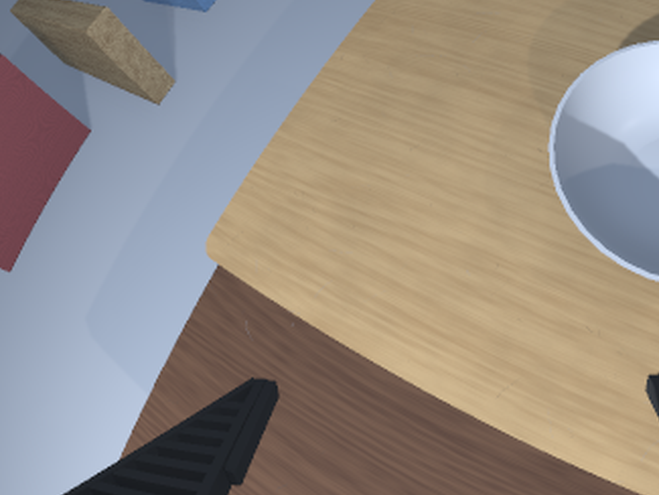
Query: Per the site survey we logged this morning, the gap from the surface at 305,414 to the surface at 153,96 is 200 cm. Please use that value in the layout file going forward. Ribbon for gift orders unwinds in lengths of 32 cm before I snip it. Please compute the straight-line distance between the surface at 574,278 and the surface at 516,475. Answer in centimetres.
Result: 16.6 cm.
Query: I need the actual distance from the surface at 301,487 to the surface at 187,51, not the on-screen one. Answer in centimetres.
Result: 221.5 cm.
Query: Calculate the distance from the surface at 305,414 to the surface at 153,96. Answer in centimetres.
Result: 200 cm.
